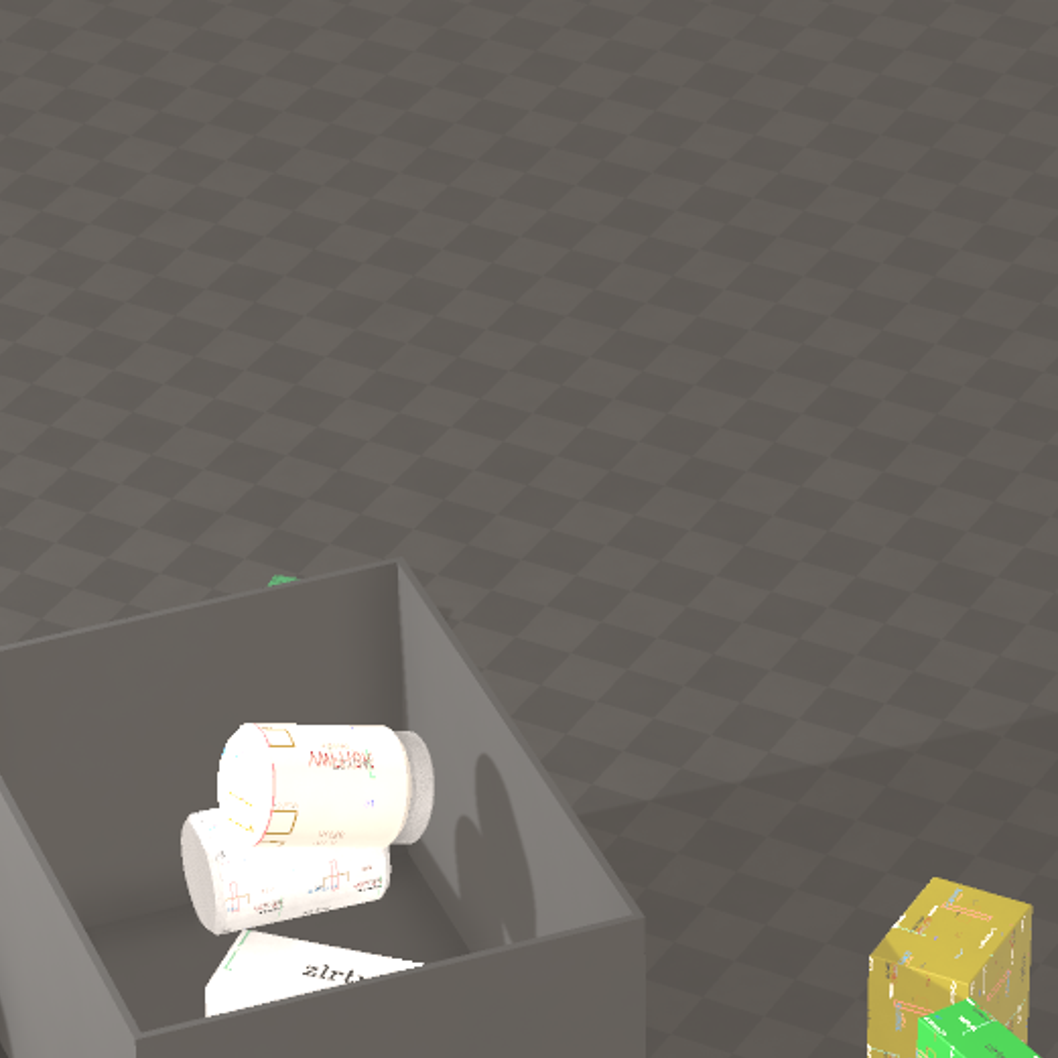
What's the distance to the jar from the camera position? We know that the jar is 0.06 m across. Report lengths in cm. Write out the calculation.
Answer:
True size ≈ 6.0 cm (as stated)
Edge pixels: (324, 848), (327, 726)
Size in the image = √((327 − 324)² + (848 − 726)²) = 122 px
Focal length ≈ 6190 px
Depth = focal length × true size ÷ size in the image = 6190 × 6.0 ÷ 122 = 304.4 cm
